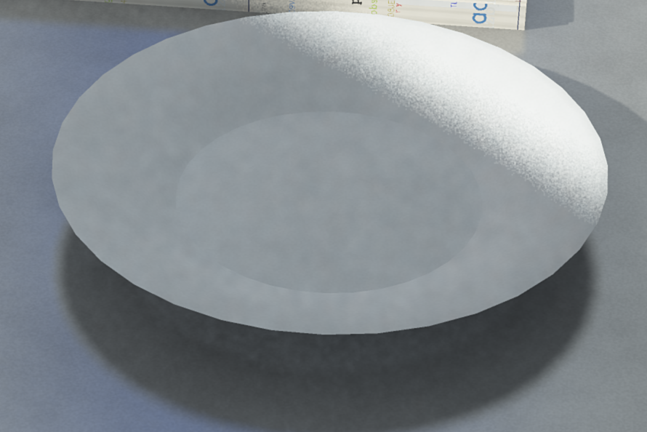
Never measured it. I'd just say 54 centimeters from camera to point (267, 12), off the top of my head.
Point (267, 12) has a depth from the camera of 72.9 centimeters.
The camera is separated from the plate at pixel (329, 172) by 65.7 centimeters.
